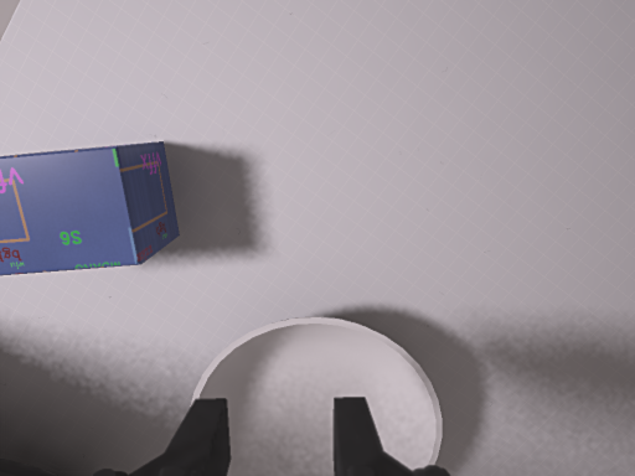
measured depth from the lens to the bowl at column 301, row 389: 238 millimeters
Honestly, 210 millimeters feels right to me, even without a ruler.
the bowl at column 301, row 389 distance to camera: 238 millimeters
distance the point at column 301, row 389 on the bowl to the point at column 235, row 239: 90 millimeters
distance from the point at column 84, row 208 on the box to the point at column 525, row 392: 236 millimeters
